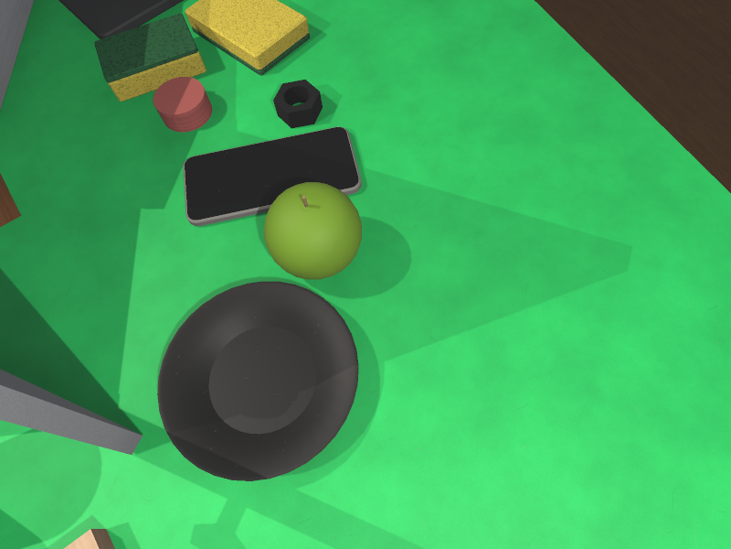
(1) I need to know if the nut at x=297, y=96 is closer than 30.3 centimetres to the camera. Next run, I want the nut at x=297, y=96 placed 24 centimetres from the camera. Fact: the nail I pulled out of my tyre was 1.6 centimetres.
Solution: No
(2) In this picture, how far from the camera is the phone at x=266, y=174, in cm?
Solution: The phone at x=266, y=174 sits 44.4 centimetres from the camera.
